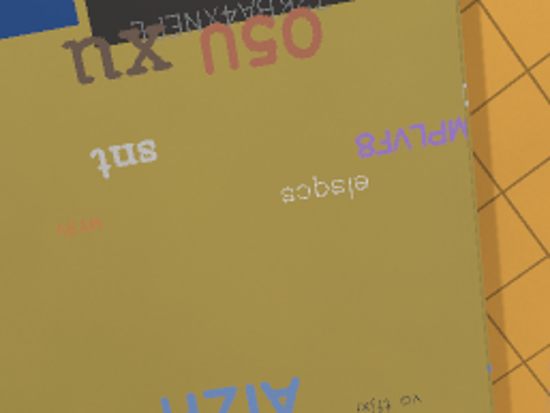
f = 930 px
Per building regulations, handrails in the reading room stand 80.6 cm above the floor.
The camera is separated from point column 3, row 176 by 18.5 cm.
